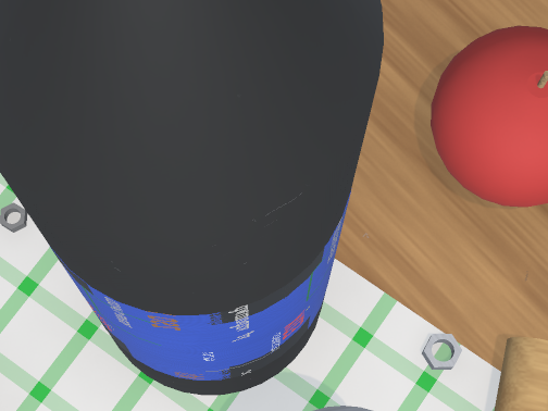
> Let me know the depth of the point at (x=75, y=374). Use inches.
Maybe 17.8in.
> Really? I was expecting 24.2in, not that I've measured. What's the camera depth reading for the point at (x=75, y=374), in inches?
That's 17.8in.
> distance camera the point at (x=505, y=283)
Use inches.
It's roughly 18.3in from the lens.
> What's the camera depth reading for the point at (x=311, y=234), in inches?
It's roughly 10.7in from the lens.
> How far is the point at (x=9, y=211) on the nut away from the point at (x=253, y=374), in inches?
About 4.8in apart.
